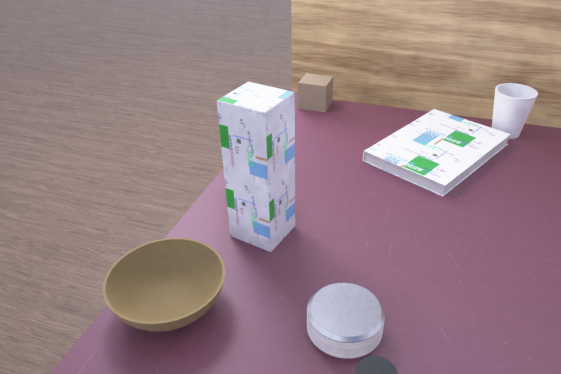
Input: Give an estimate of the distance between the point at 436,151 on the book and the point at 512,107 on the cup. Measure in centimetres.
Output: Straight-line distance, the point at 436,151 on the book to the point at 512,107 on the cup: 16.8 cm.
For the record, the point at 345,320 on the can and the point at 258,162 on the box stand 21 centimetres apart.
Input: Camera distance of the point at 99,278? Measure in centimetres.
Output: Along the camera's viewing axis, the point at 99,278 is 162.9 cm out.
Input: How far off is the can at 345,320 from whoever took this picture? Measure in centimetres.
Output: The can at 345,320 has a depth from the camera of 52.8 cm.
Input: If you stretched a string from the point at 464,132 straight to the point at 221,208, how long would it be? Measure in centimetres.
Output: In the real scene, the point at 464,132 and the point at 221,208 are separated by 47 cm, point to point.
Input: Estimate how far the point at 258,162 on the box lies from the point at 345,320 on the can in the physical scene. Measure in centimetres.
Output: Between the point at 345,320 on the can and the point at 258,162 on the box, the distance is 21 cm.
